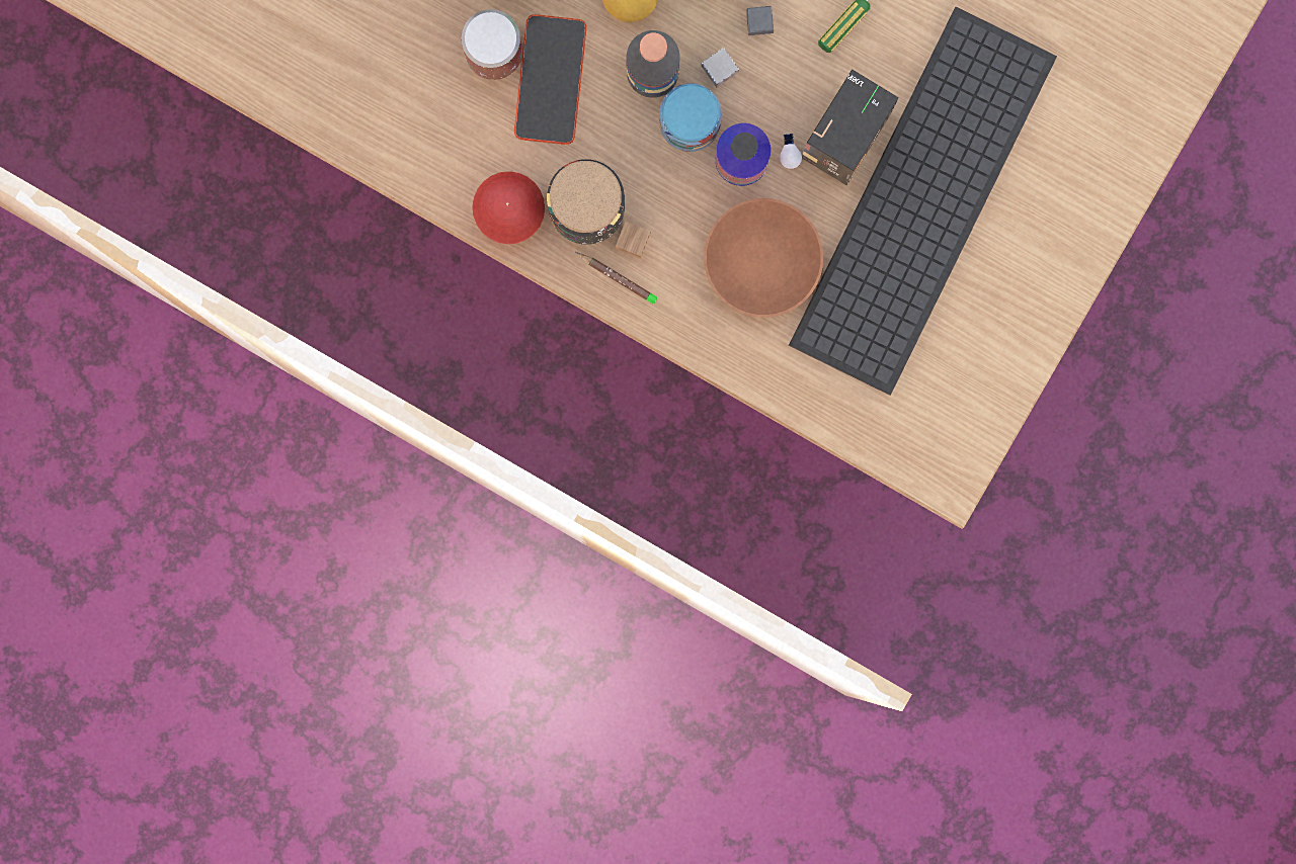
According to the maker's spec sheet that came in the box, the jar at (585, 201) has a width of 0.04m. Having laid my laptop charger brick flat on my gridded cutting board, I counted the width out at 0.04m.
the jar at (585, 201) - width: 0.04m
